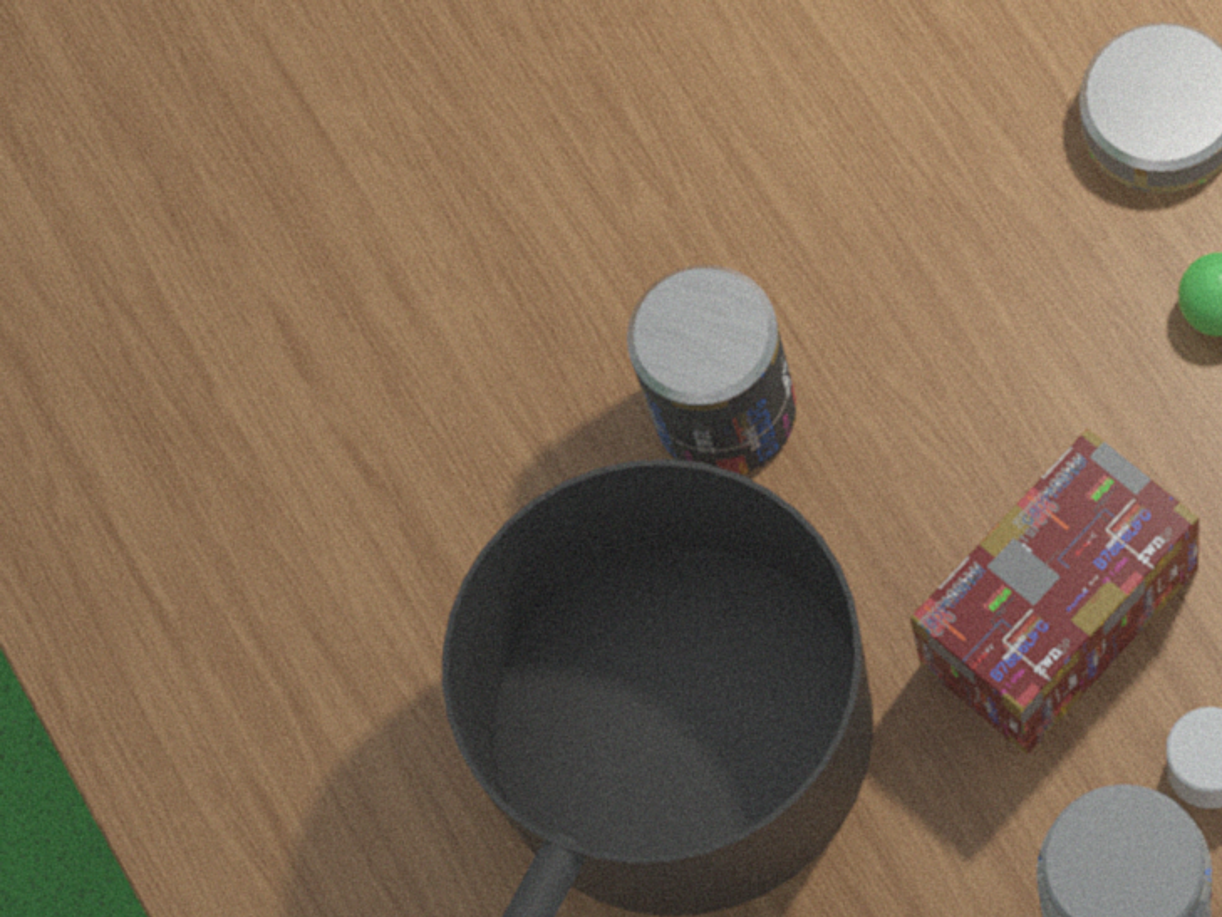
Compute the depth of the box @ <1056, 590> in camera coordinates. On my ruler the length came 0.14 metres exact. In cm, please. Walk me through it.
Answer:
Actual span = 14.0 cm (your figure)
Endpoints: (959, 696), (1154, 483)
Span in pixels = √((1154 - 959)² + (696 - 483)²) = 289 px
Focal length ≈ 3780 px
Depth = focal length × actual span / span in pixels = 3780 × 14.0 / 289 = 183.1 cm
